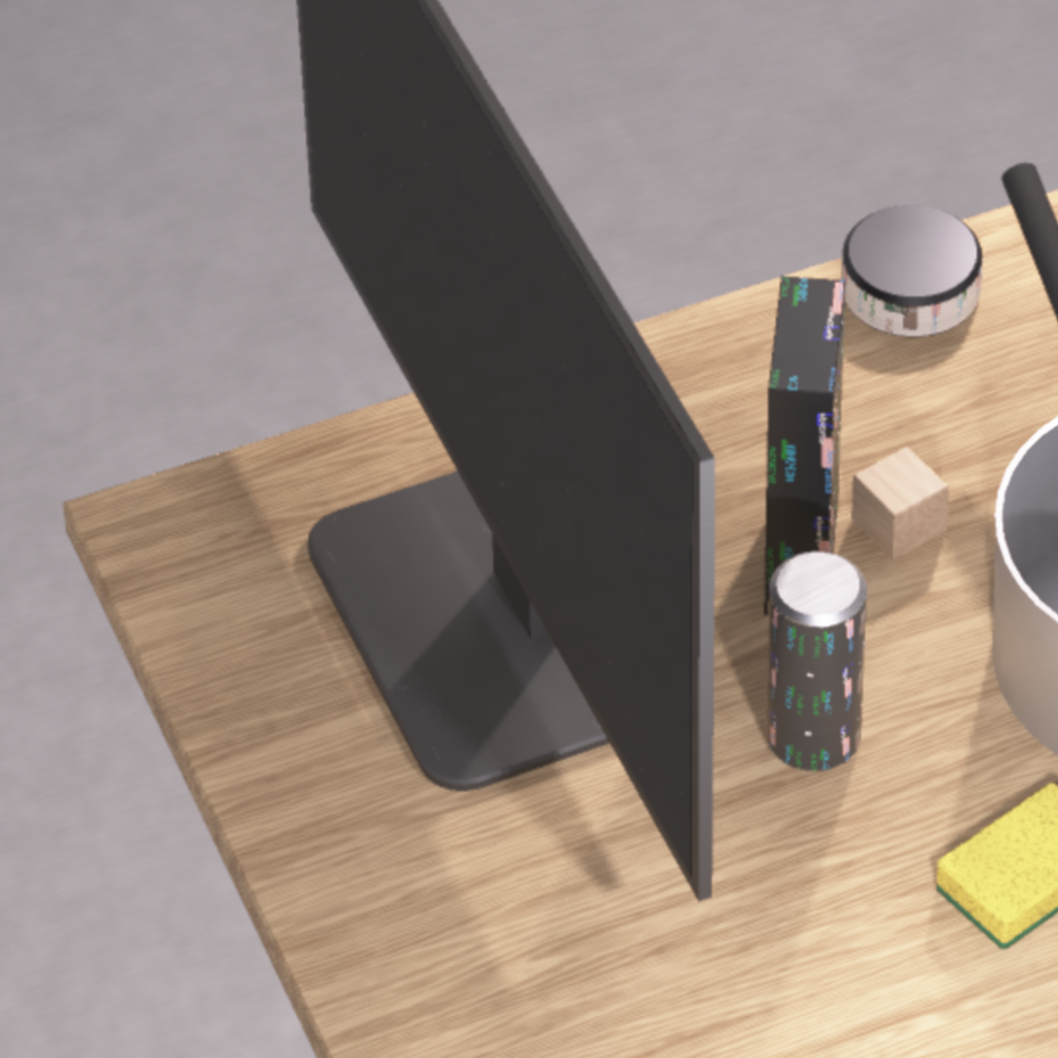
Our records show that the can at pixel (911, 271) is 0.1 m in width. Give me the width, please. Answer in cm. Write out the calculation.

Physical size = 10.0 cm (your figure)
So the width is 10.0 cm.
